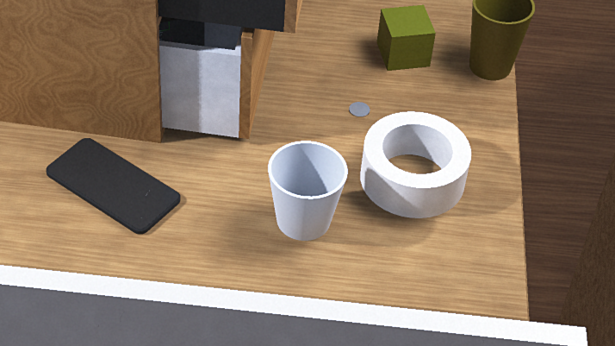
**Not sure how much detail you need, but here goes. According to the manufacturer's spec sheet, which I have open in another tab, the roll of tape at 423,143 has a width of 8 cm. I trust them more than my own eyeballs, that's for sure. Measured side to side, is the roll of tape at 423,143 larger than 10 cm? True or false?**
False.

